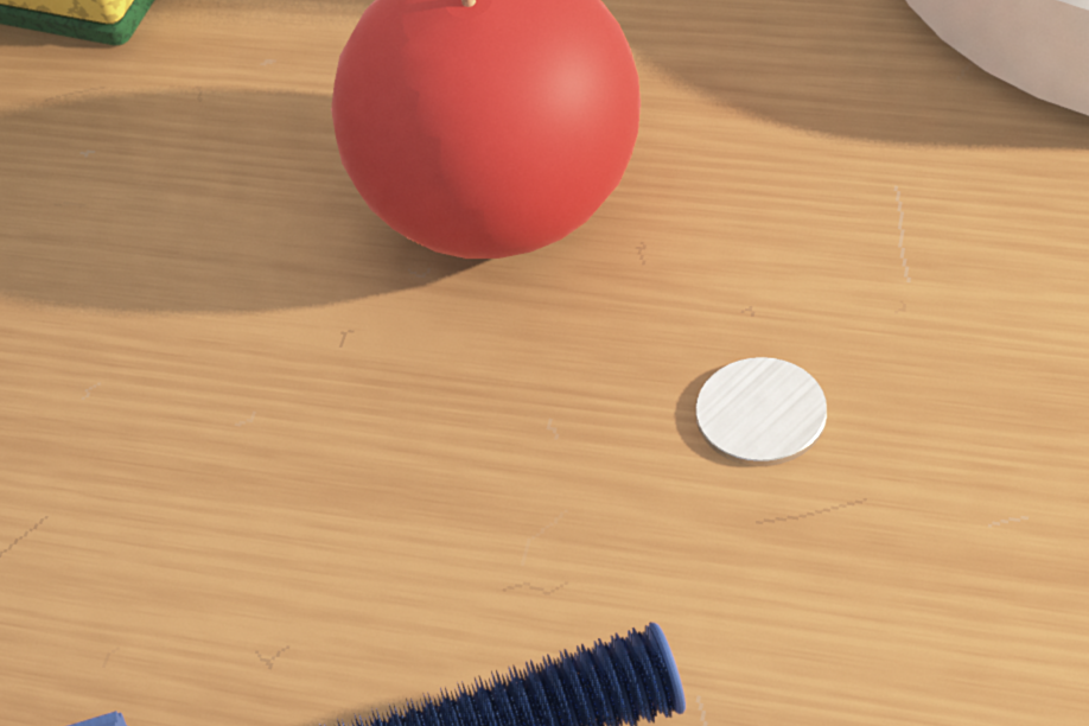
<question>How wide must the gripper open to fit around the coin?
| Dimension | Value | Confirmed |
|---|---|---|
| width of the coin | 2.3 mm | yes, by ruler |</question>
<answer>I think there's been a mix-up: it looks like 2.3 cm, not 2.3 mm.</answer>
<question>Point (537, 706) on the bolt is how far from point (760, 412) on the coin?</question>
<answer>Around 8.5 cm.</answer>
